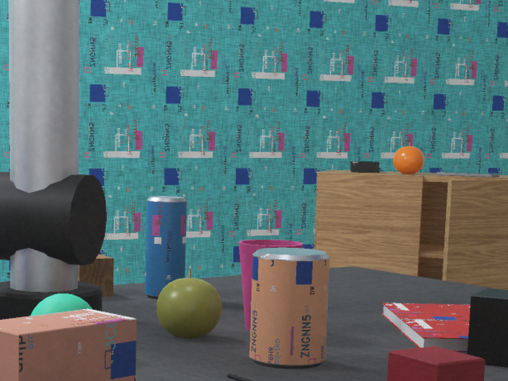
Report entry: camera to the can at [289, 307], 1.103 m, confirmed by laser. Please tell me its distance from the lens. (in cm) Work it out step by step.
Distance = 110.3 cm (your figure)
Answer: 110.3 cm
